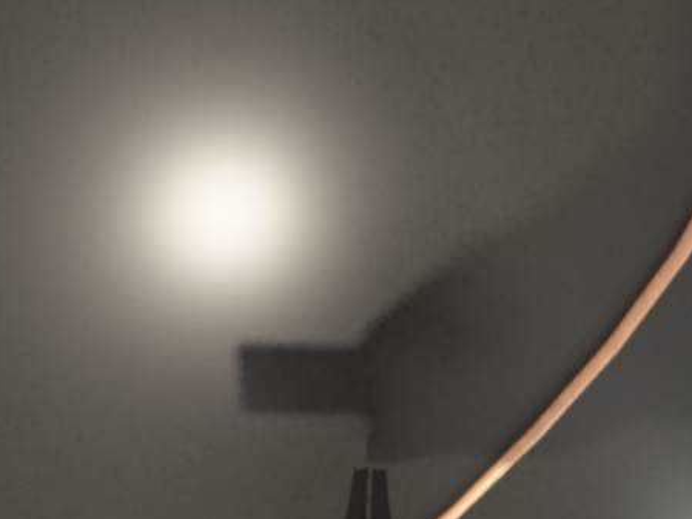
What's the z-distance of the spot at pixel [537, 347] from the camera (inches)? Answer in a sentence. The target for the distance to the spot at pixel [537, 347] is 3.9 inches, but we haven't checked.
It's 5.3 inches away.
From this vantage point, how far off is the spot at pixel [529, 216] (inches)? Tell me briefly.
4.8 inches, roughly.
